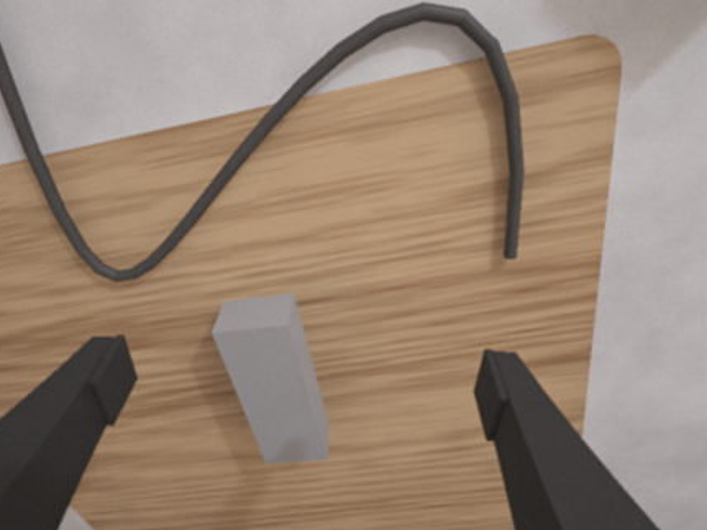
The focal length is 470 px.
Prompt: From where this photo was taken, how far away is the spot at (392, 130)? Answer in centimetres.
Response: 16.5 centimetres

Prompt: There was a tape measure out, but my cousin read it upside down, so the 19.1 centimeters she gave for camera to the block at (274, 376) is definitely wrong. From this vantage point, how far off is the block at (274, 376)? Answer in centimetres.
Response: 20.5 centimetres

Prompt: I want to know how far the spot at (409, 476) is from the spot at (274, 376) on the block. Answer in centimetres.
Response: 13 centimetres

